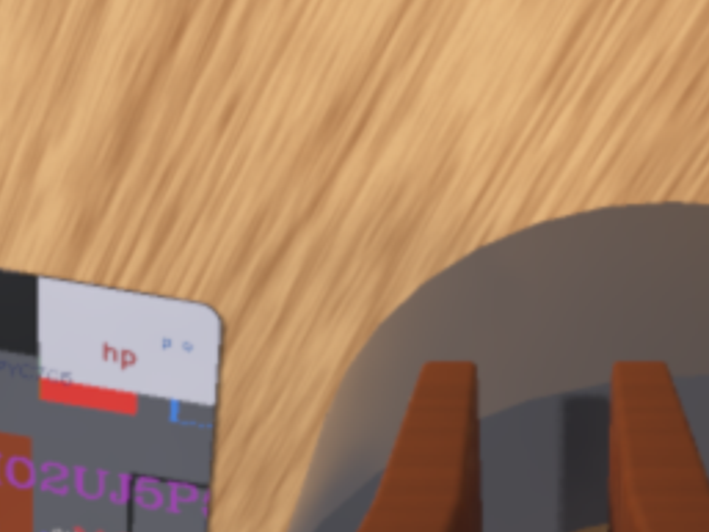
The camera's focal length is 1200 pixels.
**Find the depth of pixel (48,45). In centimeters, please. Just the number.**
17.1

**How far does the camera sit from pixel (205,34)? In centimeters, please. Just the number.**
16.6

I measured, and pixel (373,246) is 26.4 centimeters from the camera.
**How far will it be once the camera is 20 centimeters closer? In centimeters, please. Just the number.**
6.4

